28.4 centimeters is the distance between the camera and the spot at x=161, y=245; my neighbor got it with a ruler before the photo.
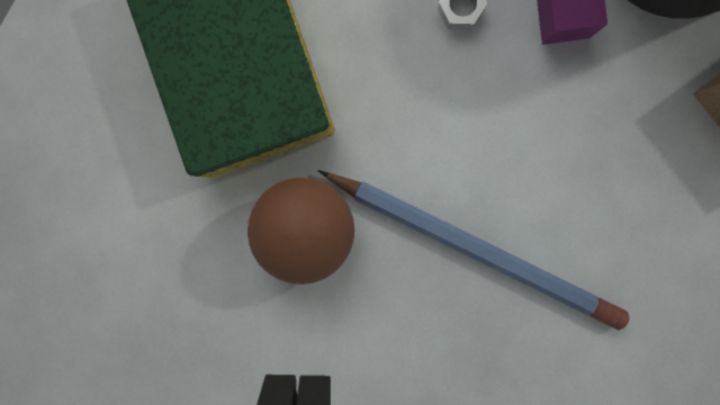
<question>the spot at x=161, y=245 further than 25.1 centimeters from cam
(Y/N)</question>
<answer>Y</answer>
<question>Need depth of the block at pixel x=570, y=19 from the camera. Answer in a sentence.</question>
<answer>The camera sees the block at pixel x=570, y=19 at a depth of 24.6 centimeters.</answer>
